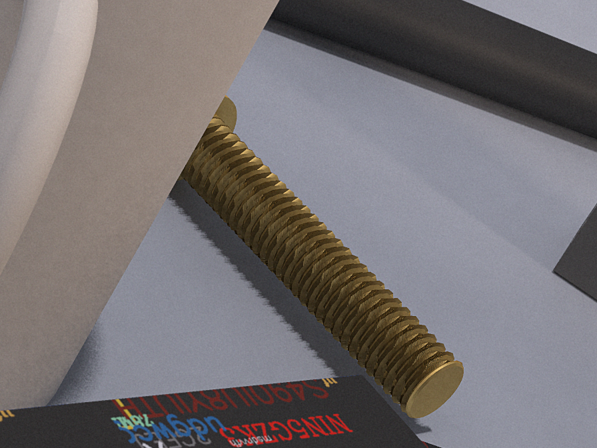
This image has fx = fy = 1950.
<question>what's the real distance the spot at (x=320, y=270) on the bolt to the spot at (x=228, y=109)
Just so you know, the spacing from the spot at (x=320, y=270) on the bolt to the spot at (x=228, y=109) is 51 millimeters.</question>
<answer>51 millimeters</answer>
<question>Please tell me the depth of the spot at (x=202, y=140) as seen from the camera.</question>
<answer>~431 millimeters</answer>
